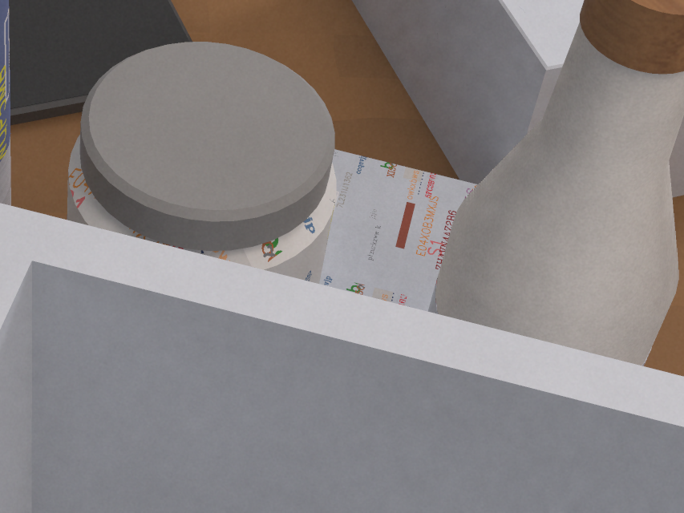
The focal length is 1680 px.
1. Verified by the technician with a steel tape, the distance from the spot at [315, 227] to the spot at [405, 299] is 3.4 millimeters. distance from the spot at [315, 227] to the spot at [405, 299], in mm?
It looks closer to 126 millimeters, so I'd double-check that 3.4 millimeters.
